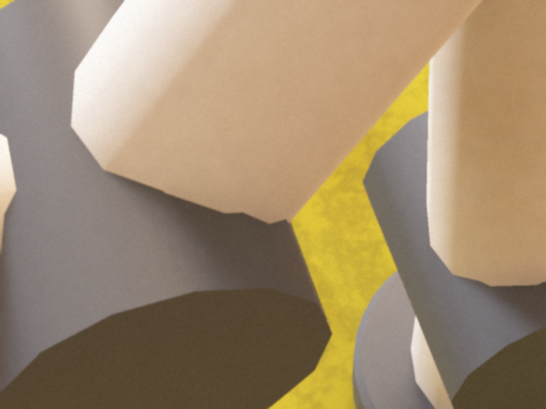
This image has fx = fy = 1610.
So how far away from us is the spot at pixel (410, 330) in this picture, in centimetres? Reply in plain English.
Its depth is about 83.7 centimetres.
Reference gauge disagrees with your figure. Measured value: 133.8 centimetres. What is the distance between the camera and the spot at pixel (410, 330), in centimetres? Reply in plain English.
No need to estimate: it's 133.8 centimetres.
